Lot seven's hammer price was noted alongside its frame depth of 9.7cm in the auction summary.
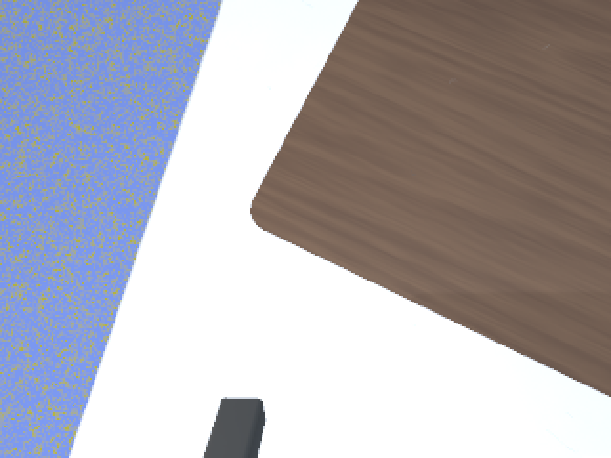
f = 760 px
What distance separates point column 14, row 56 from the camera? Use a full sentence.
The range from the camera to point column 14, row 56 is 127.9cm.
